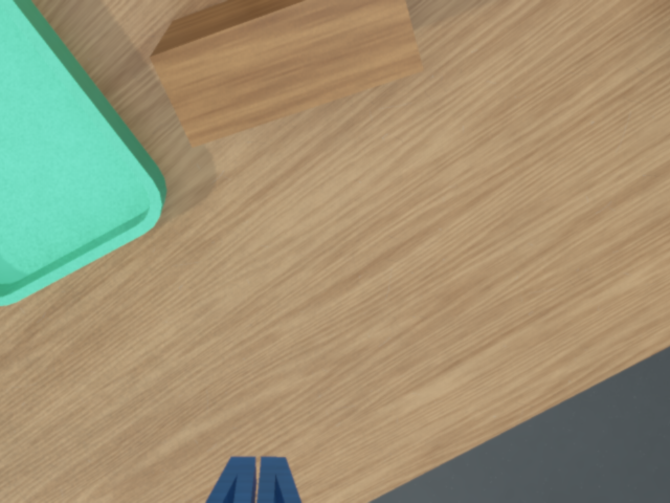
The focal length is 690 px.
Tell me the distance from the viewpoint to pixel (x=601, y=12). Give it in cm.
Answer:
40.6
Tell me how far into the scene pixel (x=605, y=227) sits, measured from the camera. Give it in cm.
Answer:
48.5
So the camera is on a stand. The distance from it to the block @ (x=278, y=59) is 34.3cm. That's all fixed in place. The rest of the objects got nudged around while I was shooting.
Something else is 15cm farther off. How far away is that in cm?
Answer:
49.3
